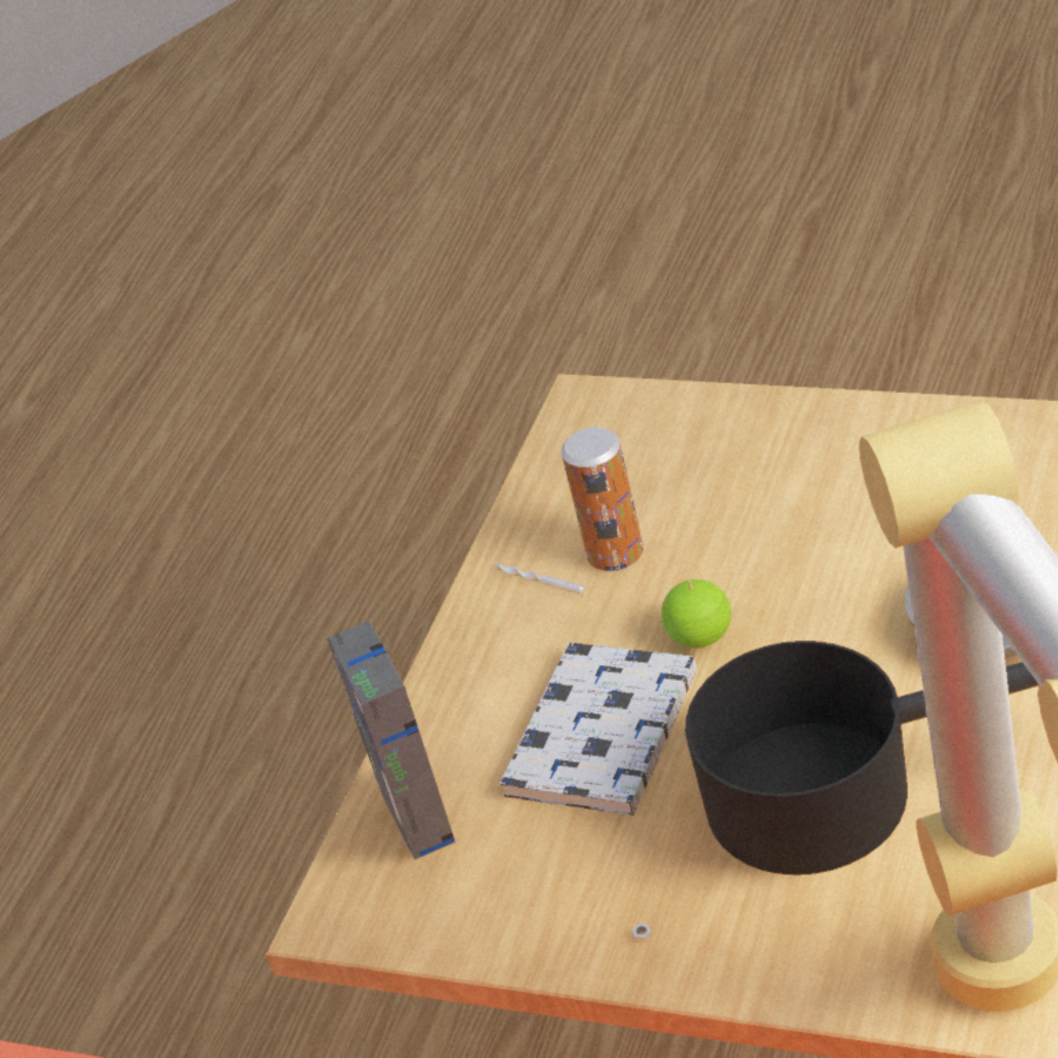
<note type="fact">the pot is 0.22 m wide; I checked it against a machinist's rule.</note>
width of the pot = 0.22 m.
